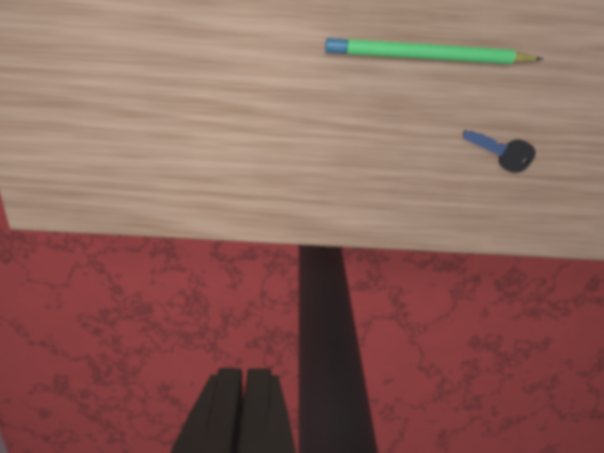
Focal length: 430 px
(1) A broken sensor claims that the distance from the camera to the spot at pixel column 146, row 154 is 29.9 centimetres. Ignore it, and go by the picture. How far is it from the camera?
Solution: 30.6 centimetres
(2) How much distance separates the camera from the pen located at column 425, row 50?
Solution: 26.9 centimetres
